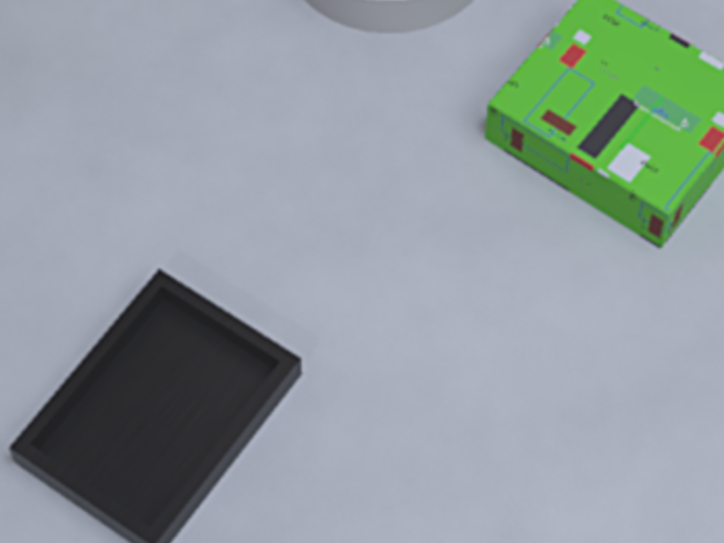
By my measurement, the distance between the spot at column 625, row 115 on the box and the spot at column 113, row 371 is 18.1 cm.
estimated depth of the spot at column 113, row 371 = 63.1 cm.
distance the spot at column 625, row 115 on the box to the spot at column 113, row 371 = 18.1 cm.
